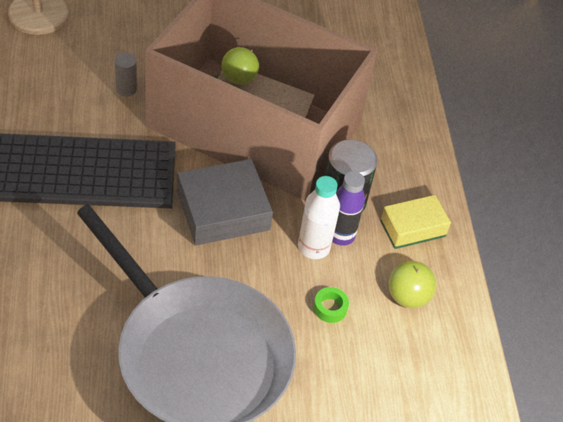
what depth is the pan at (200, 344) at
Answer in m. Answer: ~1.43 metres
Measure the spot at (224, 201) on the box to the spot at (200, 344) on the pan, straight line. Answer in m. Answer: ~0.23 metres
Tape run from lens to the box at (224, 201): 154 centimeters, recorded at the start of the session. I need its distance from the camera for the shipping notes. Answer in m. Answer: 1.54 metres
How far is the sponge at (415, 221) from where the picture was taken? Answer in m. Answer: ~1.56 metres
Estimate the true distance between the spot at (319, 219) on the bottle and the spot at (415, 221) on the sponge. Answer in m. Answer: ~0.18 metres
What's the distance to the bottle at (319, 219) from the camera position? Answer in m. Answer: ~1.47 metres
